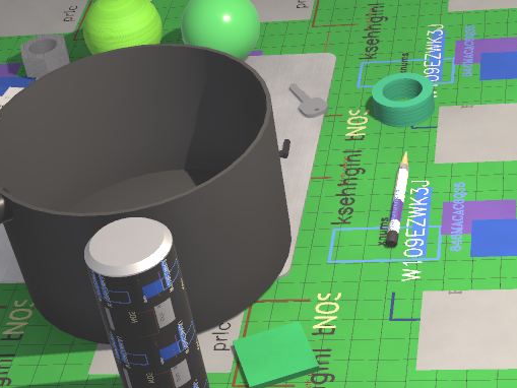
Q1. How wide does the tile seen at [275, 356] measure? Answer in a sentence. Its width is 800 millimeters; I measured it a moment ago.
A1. It looks closer to 47 millimeters, so I'd double-check that 800 millimeters.

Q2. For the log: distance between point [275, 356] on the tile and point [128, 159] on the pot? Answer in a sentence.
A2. They're about 243 millimeters apart.

